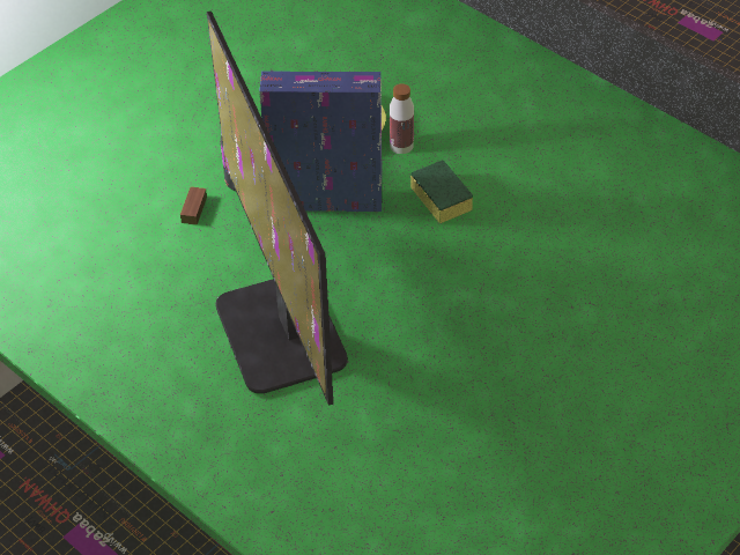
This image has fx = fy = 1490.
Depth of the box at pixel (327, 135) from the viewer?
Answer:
It's roughly 2.5 m from the lens.
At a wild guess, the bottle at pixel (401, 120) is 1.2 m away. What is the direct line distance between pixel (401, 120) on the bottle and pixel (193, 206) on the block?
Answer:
0.4 m or so.
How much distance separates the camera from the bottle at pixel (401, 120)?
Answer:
About 2.7 m from the camera.
